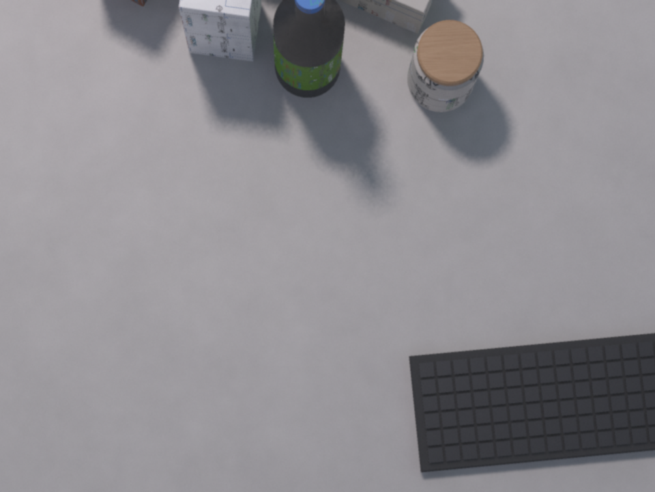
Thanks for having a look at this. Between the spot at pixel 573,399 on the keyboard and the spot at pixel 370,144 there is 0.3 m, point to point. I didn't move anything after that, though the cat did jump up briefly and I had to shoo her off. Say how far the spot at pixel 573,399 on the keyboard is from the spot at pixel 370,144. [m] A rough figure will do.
As the crow flies, the spot at pixel 573,399 on the keyboard to the spot at pixel 370,144 is 0.3 m.
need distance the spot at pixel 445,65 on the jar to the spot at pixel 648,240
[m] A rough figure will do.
Measured point to point, the spot at pixel 445,65 on the jar and the spot at pixel 648,240 are 0.3 m apart.
